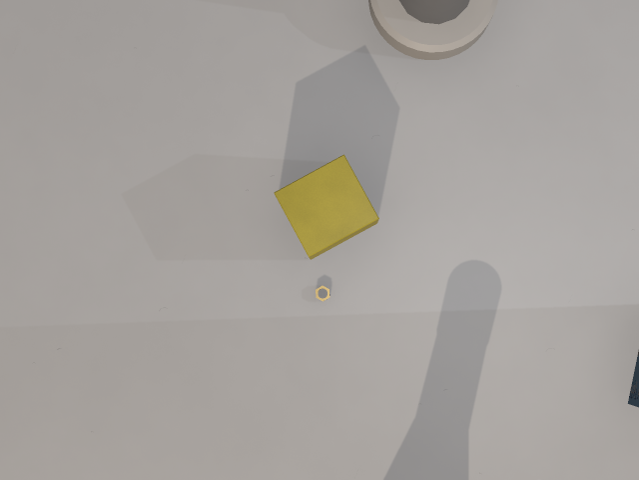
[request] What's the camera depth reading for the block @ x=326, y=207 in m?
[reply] ~0.828 m
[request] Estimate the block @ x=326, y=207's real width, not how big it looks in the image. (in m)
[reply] ~0.053 m
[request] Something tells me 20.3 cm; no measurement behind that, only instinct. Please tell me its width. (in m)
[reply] ~0.053 m
